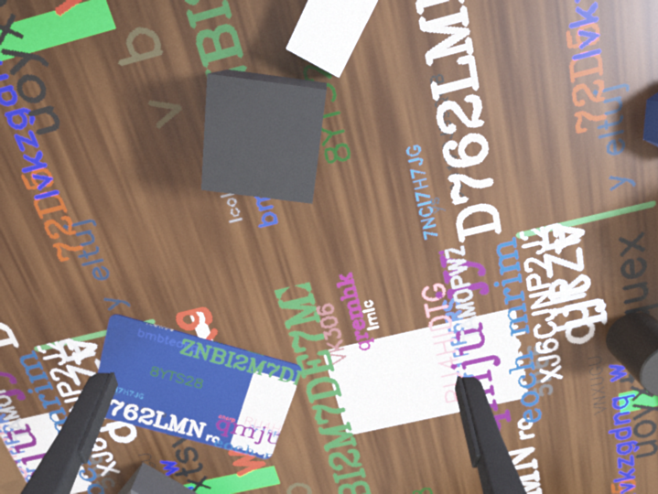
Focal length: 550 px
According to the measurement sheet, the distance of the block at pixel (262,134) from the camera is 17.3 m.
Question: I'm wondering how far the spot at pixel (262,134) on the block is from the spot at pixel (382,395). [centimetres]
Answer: 13.6 centimeters

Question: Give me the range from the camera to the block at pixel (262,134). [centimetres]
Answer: That 17.3 m doesn't fit this picture. I'd estimate 17.3 centimeters.

